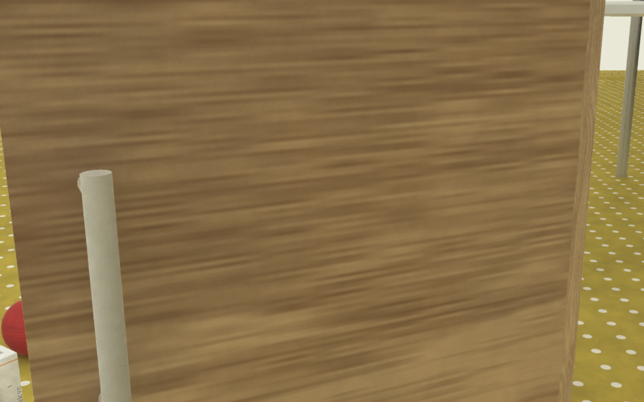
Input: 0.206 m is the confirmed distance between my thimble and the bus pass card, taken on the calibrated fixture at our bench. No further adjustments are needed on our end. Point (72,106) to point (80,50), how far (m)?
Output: 0.021 m
